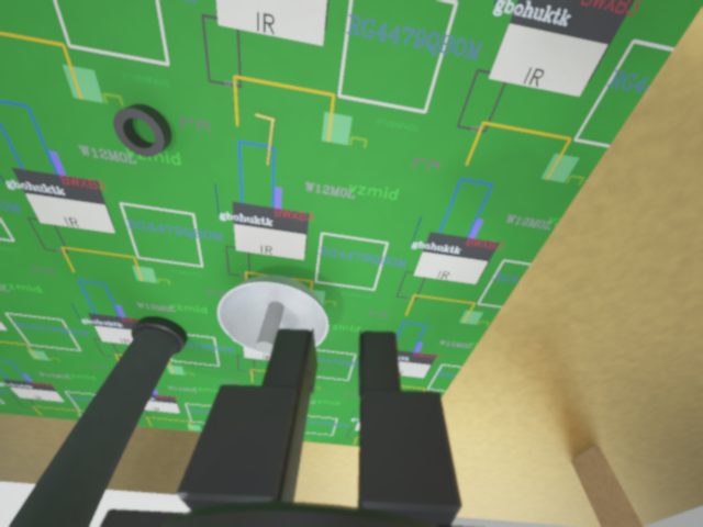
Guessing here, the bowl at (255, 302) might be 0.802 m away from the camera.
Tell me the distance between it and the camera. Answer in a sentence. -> The z-distance from the camera to the bowl at (255, 302) is 0.522 m.
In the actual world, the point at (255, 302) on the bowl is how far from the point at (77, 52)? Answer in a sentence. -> Measured point to point, the point at (255, 302) on the bowl and the point at (77, 52) are 0.36 m apart.
